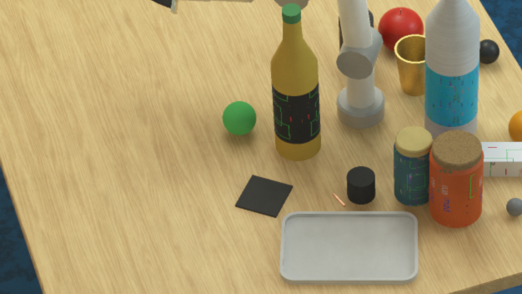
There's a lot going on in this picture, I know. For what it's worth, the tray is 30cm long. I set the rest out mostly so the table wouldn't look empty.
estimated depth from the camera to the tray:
463cm
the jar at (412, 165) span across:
8cm
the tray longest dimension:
30cm
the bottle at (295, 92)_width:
10cm
